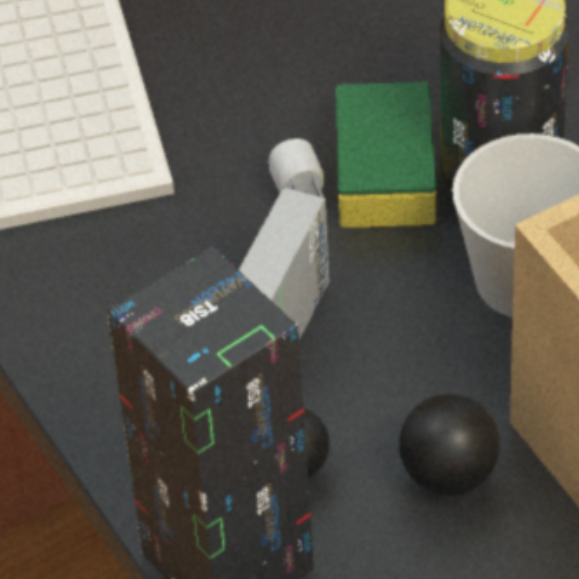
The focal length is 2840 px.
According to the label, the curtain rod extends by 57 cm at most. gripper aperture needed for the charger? ~3 cm
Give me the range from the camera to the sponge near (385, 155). ~172 cm
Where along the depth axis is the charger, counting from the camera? ~171 cm
